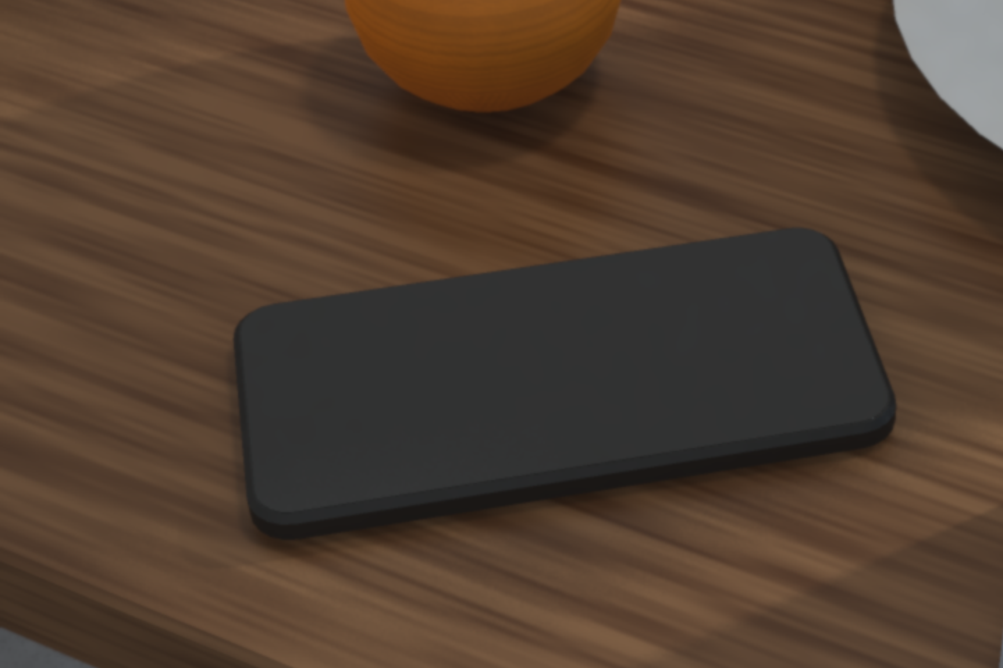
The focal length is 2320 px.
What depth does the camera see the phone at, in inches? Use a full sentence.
The z-distance from the camera to the phone is 20.7 inches.
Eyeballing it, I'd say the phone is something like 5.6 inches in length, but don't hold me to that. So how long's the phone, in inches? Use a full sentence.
Along its longest axis, the phone measures 5.7 inches.
